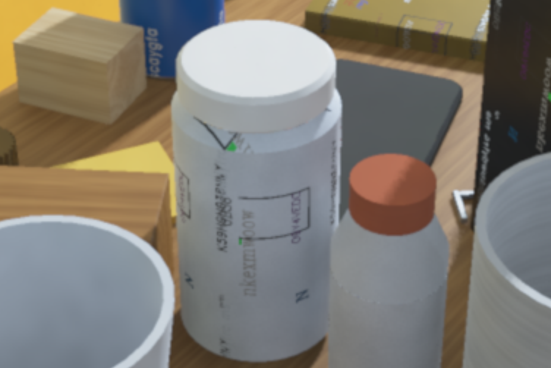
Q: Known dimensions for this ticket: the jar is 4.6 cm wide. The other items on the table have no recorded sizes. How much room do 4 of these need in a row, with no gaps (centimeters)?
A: 18.4 centimetres
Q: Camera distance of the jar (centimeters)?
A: 39.1 centimetres
